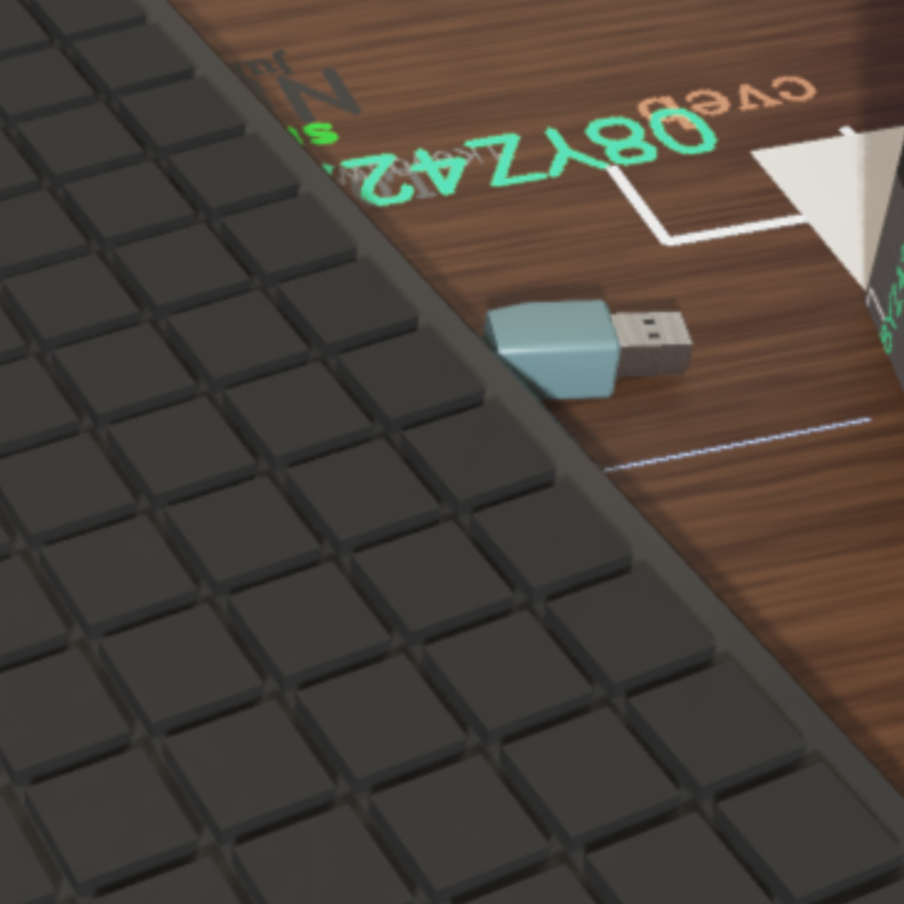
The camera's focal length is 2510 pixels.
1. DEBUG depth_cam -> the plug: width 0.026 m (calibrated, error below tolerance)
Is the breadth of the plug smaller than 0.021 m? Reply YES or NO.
NO.
